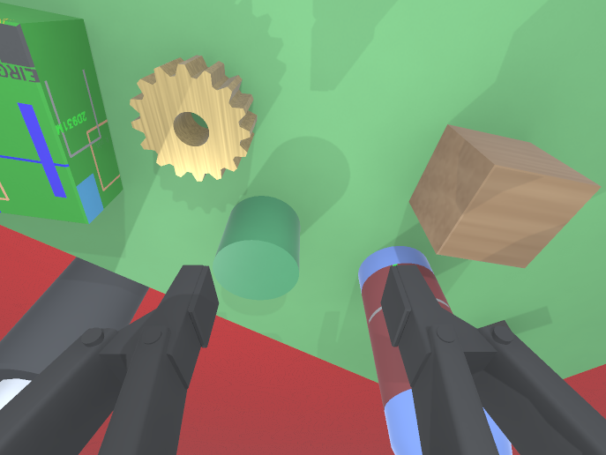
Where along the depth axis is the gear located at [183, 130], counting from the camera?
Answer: Approx. 12.2 cm
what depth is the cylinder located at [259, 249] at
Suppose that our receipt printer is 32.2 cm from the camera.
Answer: Approx. 13.2 cm
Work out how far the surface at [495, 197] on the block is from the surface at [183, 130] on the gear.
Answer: Approx. 12.6 cm
